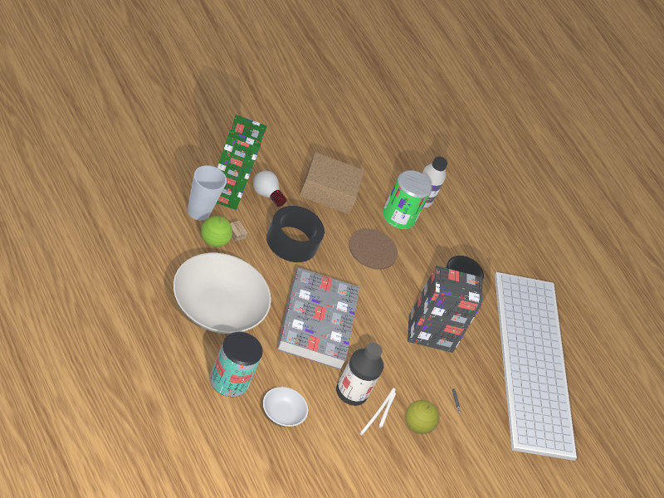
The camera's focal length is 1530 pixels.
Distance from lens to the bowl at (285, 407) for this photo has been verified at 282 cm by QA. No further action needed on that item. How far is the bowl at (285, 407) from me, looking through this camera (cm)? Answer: 282 cm
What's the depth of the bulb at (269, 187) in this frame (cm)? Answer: 311 cm
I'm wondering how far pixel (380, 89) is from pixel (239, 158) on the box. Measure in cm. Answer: 58 cm
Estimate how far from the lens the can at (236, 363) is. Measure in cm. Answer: 272 cm
